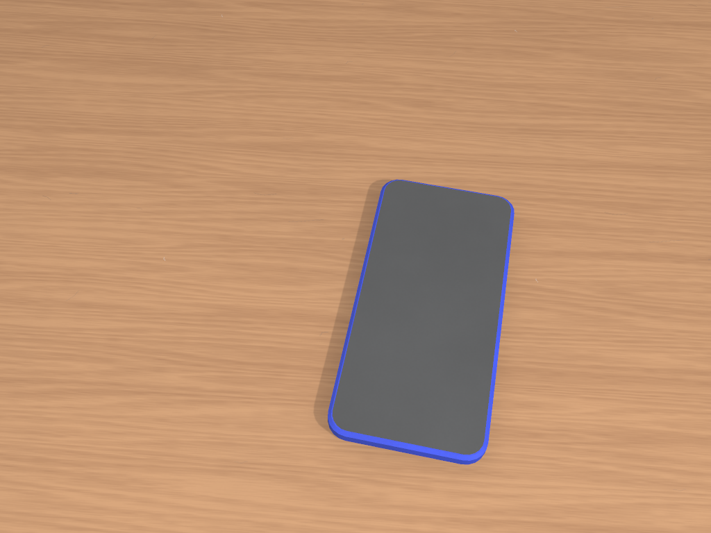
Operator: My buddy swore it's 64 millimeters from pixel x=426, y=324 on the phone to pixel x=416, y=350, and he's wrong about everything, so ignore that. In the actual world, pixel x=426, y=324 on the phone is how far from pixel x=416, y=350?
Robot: 14 millimeters.
